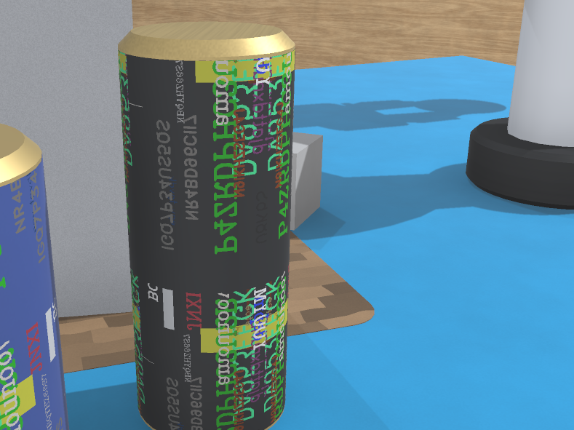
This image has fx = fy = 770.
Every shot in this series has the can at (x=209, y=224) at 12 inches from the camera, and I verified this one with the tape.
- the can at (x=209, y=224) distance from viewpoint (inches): 12
